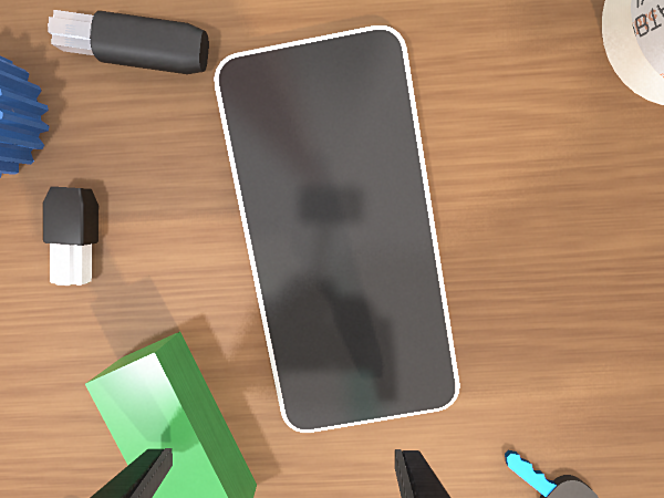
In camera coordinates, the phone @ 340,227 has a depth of 15.4 cm.
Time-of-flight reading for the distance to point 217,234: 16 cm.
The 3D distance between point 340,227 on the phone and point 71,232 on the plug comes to 9.6 cm.
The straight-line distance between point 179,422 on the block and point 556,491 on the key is 14.7 cm.
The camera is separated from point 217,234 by 16 cm.
